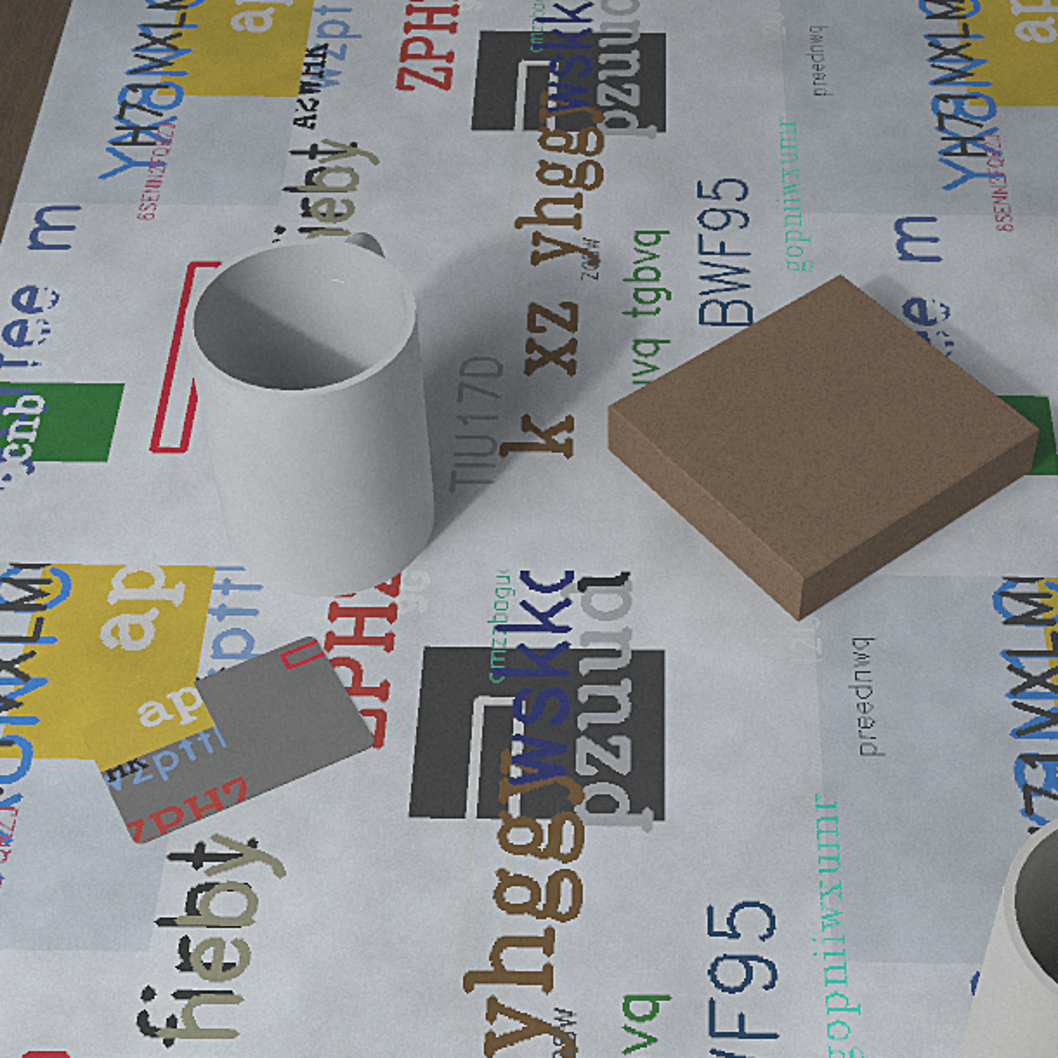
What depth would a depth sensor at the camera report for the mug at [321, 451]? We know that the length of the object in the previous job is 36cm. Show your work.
Actual size ~ 12.4 cm
Endpoints: (284, 242), (354, 592)
Apparent size = sqrt((354 - 284)**2 + (592 - 242)**2) = 357 px
Focal length ~ 2140 px
Distance = focal length * actual size / apparent size = 2140 * 12.4 / 357 = 74.3 cm
